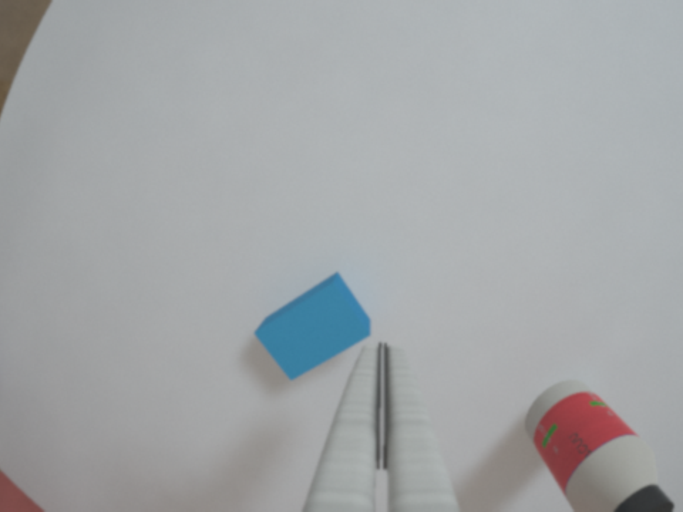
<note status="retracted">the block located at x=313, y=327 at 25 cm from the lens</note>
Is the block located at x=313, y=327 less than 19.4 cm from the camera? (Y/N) Y
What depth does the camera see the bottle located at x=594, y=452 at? Depth: 11.7 cm.
